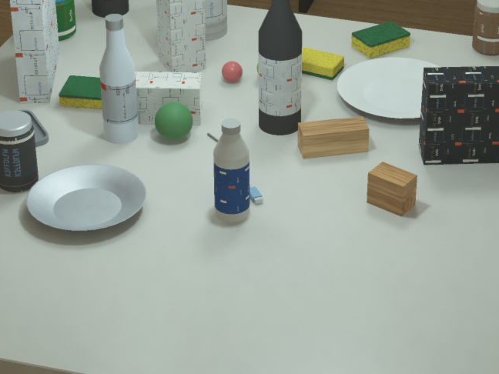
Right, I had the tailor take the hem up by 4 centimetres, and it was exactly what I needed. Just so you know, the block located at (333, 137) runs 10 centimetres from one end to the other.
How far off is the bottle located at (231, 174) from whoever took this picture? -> ~177 centimetres
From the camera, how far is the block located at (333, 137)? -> ~194 centimetres
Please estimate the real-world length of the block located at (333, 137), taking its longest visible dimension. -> 10 centimetres
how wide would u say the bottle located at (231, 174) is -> ~4 centimetres
